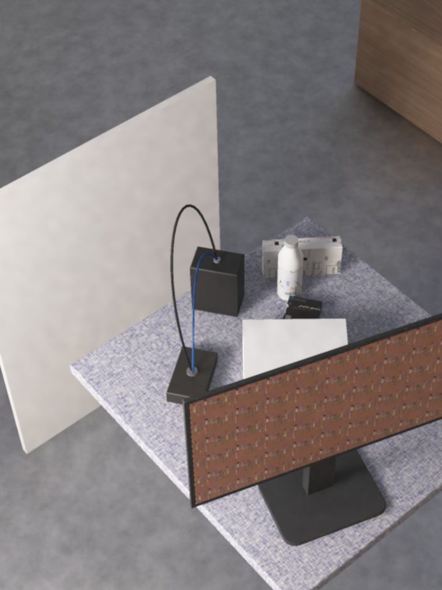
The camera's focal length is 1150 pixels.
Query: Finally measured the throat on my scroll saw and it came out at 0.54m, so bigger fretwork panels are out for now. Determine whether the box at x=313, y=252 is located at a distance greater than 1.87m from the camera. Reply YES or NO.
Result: YES.
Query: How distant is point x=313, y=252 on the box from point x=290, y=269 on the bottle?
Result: 0.1m.
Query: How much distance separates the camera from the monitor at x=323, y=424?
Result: 2.08m.
